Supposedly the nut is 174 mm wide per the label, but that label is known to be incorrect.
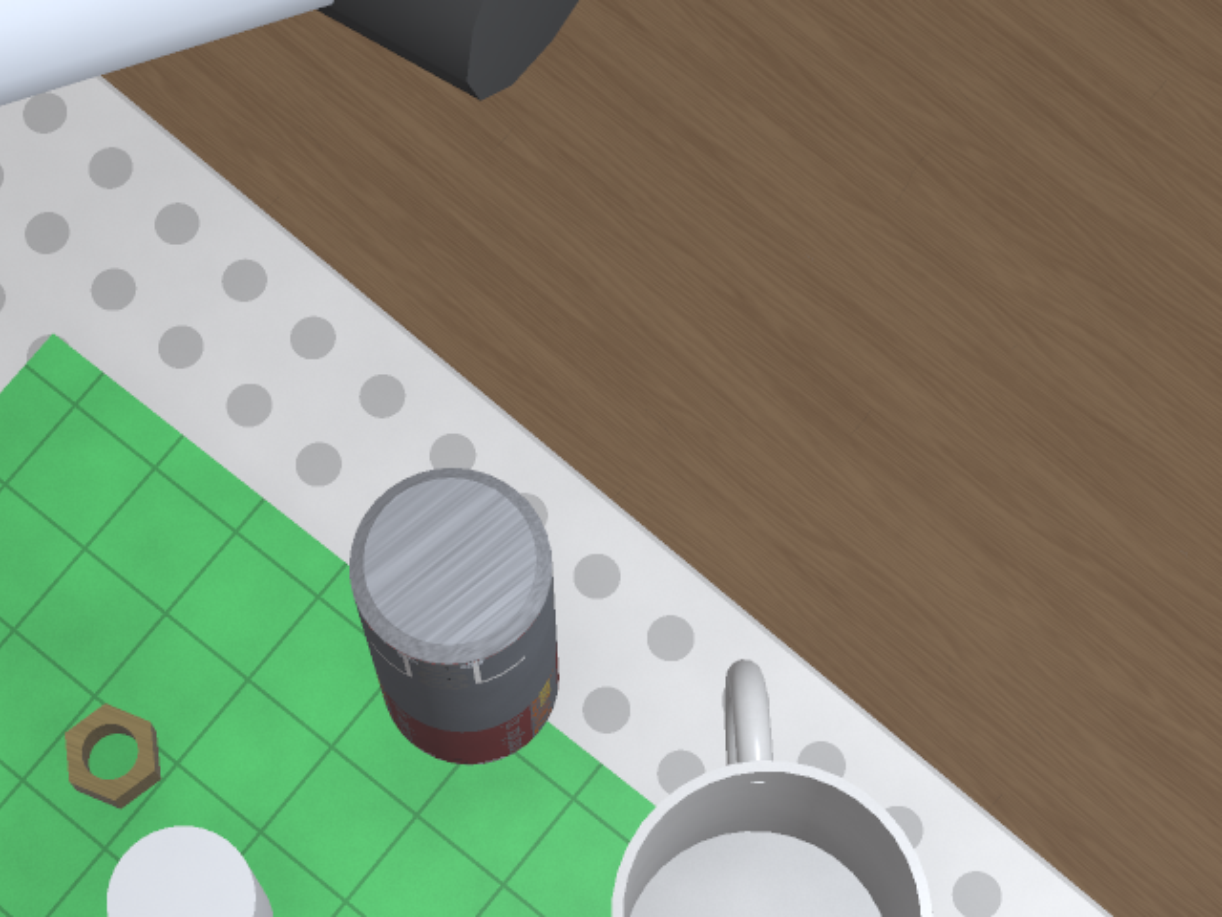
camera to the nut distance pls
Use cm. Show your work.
Actual size ≈ 2.9 cm
Edge pixels: (72, 786), (152, 726)
Size in the image = √((152 - 72)² + (786 - 726)²) = 100 px
Focal length ≈ 3120 px
Depth = focal length × actual size / size in the image = 3120 × 2.9 / 100 = 90.5 cm
